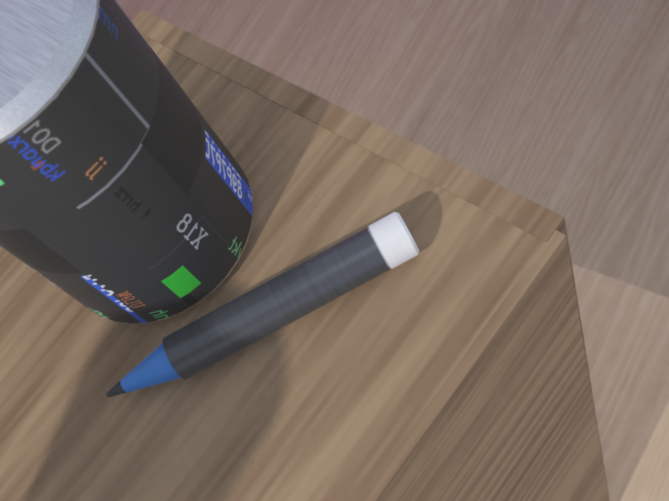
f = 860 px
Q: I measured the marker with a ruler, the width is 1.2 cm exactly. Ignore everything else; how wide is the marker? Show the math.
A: Real size: about 1.2 cm (as stated)
So the width is 1.2 cm.
